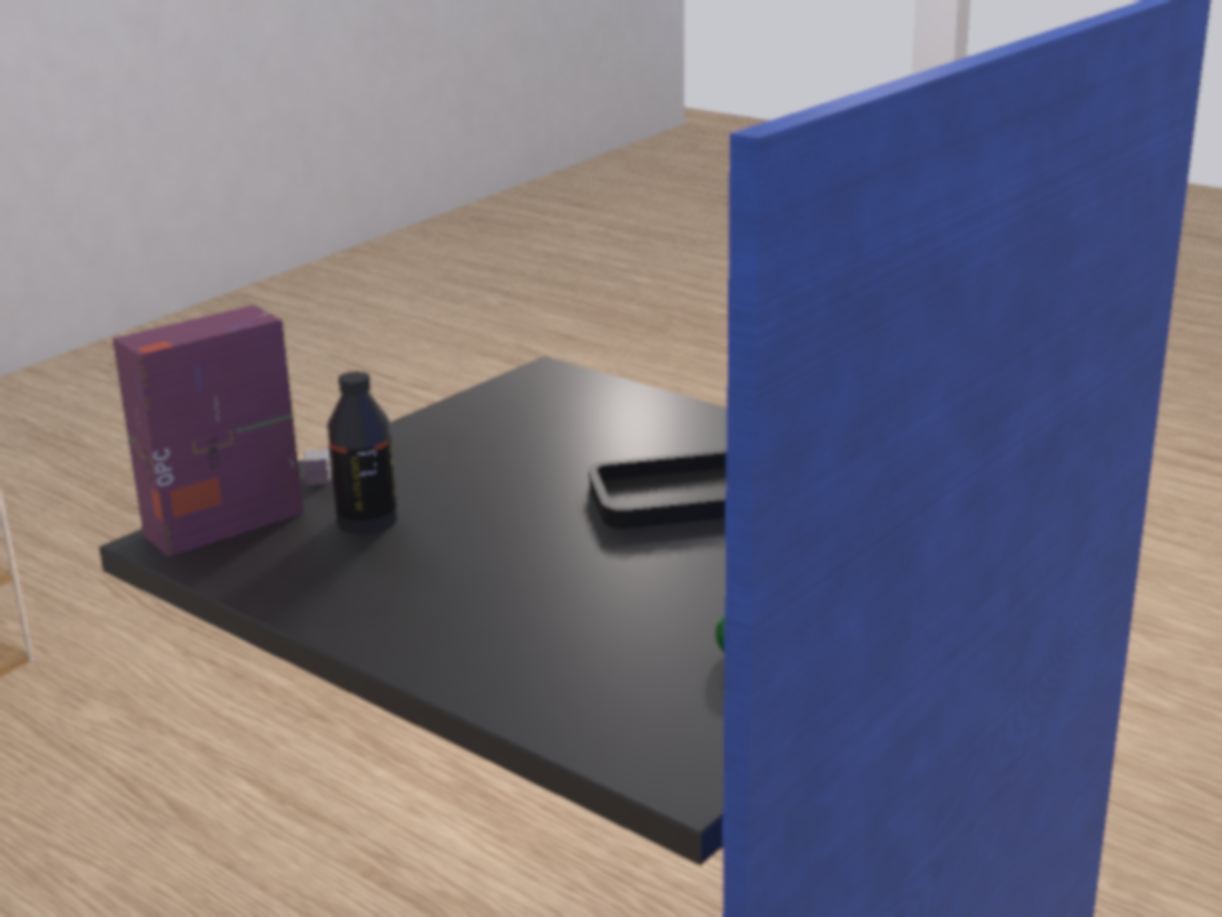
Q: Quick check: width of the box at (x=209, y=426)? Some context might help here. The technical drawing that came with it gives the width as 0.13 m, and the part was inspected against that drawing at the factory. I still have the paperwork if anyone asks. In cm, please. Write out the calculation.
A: True size = 13.0 cm, as given
No estimate is needed, so the answer is 13.0 cm.
